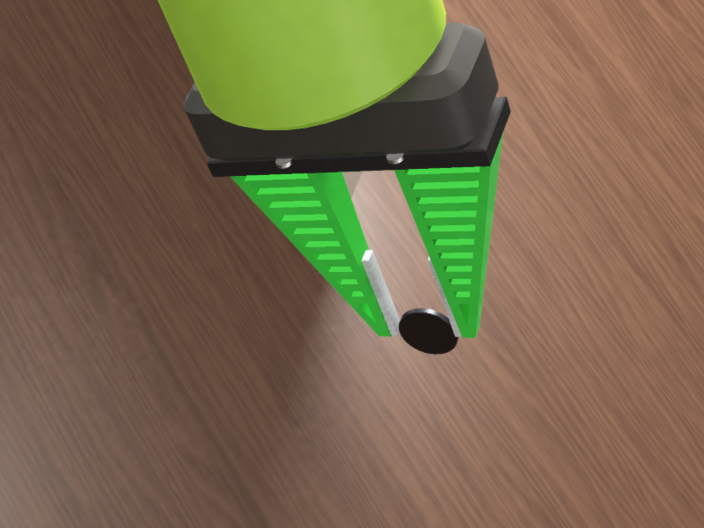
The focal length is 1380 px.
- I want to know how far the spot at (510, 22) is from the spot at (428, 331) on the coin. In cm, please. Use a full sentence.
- As the crow flies, the spot at (428, 331) on the coin to the spot at (510, 22) is 125.8 cm.
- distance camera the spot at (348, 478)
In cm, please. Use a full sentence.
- The depth at the spot at (348, 478) is 133.8 cm.
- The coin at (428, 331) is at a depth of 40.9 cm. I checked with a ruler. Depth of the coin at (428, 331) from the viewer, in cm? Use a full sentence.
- The coin at (428, 331) is at a depth of 40.9 cm.
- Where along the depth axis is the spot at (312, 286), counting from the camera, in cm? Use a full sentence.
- The spot at (312, 286) has a depth from the camera of 134 cm.
